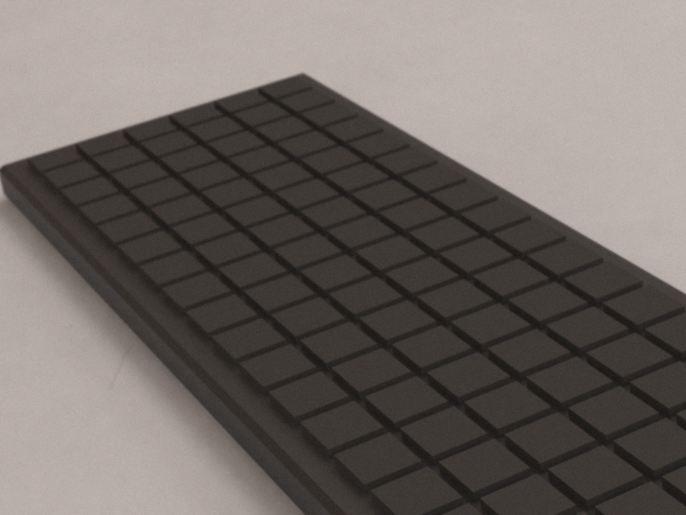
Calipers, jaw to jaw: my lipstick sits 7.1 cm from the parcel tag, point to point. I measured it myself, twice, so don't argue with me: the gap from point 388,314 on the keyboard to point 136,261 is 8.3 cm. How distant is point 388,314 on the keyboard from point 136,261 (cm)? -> 8.3
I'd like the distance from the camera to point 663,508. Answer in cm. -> 32.9
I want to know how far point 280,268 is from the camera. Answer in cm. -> 44.4
